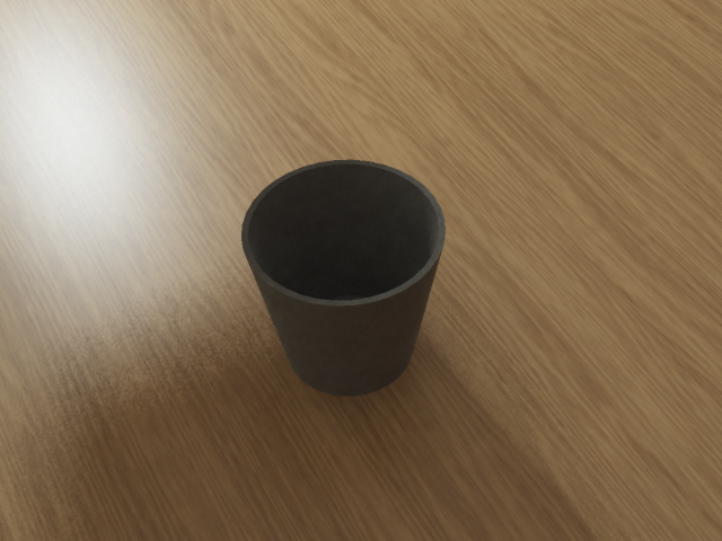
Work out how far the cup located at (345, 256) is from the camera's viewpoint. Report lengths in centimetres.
56.8
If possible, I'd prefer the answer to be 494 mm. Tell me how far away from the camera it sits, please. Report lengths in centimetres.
56.8
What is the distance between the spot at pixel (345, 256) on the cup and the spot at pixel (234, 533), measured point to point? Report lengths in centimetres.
14.9
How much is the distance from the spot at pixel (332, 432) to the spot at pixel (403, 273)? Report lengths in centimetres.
8.6
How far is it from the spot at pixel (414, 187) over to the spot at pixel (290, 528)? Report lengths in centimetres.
16.3
